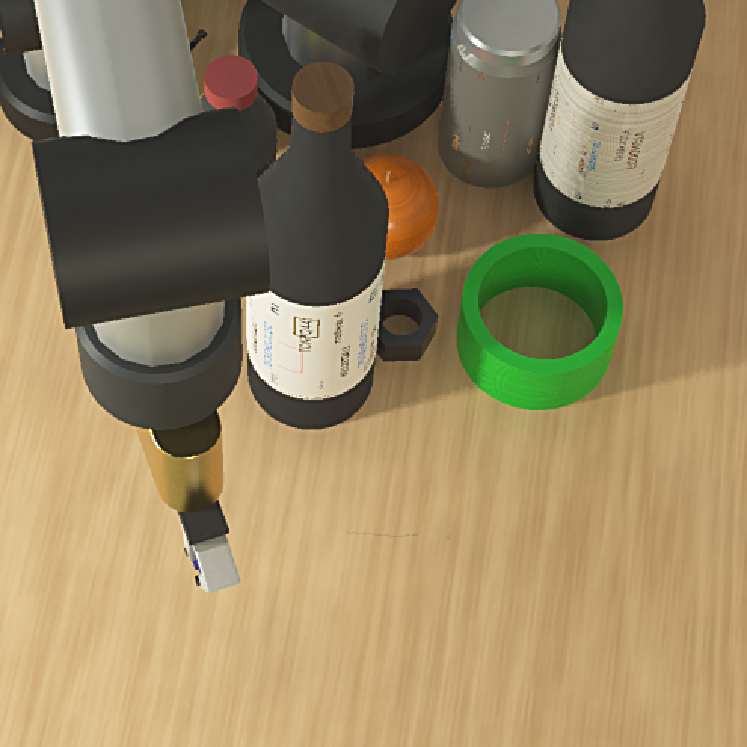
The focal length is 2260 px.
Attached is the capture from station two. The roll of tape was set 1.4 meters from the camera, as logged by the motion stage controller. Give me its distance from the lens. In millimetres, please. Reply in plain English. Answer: The roll of tape has a depth from the camera of 1400 millimeters.
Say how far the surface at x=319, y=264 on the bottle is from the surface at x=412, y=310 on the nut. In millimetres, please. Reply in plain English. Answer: From the surface at x=319, y=264 on the bottle to the surface at x=412, y=310 on the nut it is 208 millimeters.
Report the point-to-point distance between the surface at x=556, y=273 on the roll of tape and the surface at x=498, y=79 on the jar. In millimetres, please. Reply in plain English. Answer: A string stretched from the surface at x=556, y=273 on the roll of tape to the surface at x=498, y=79 on the jar would measure 135 millimeters.
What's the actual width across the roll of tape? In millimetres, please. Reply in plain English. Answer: The width of the roll of tape is 93 millimeters.
